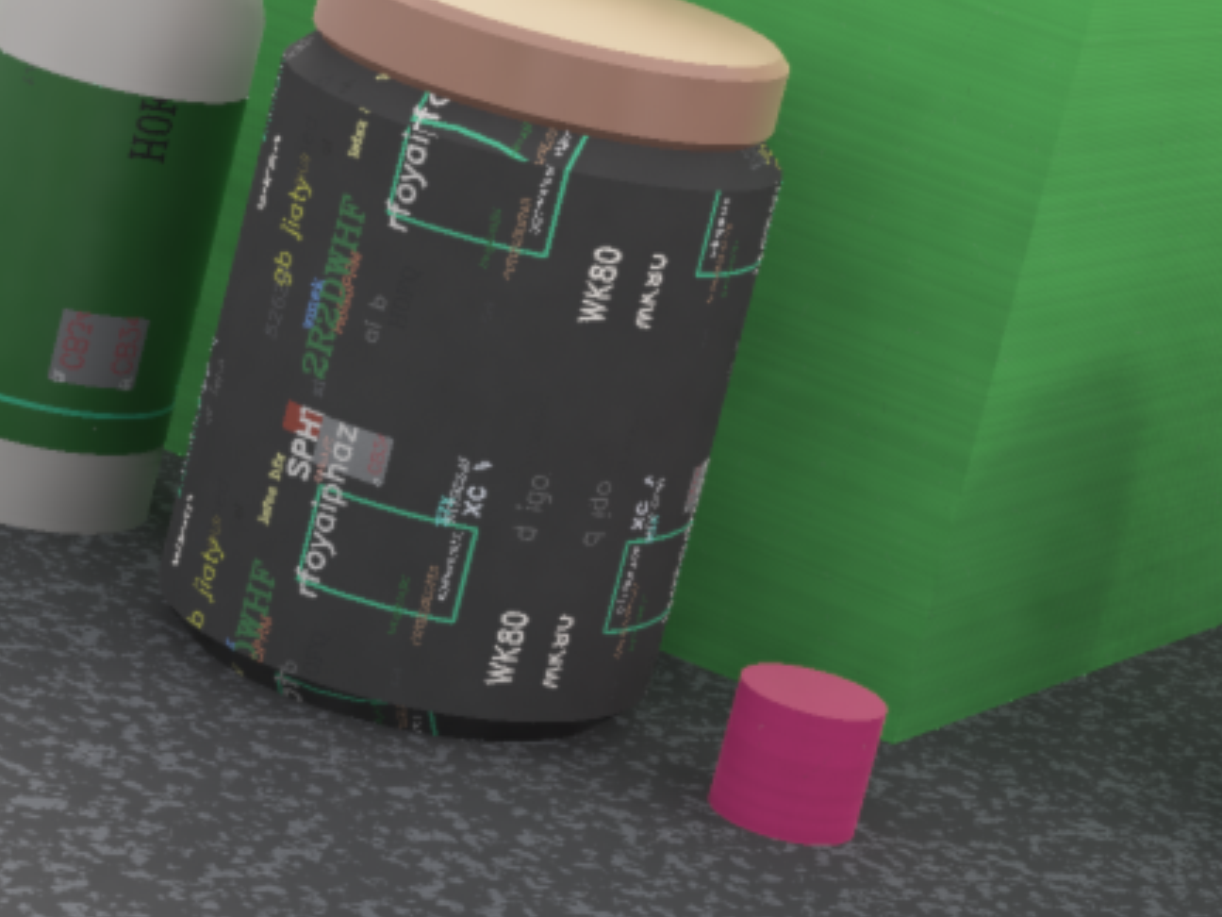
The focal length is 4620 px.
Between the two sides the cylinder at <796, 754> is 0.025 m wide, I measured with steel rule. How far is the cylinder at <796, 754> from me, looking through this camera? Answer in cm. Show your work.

Actual span = 2.5 cm (given)
Opposite edges: (724, 735), (869, 774)
Apparent span = √((869 - 724)² + (774 - 735)²) = 150 px
Distance from the camera = focal length × actual span / apparent span = 4620 × 2.5 / 150 = 77.0 cm
